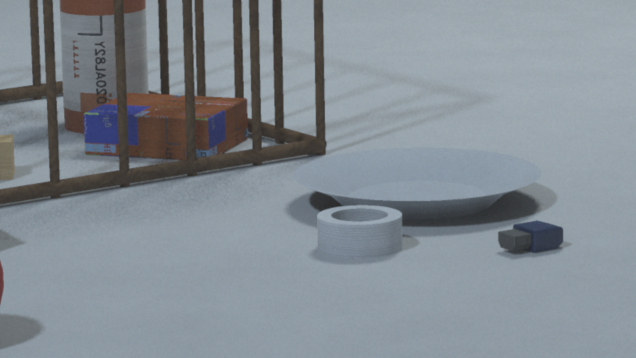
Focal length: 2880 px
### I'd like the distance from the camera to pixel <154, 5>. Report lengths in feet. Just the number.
8.1

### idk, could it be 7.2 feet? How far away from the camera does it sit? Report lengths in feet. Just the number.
8.1

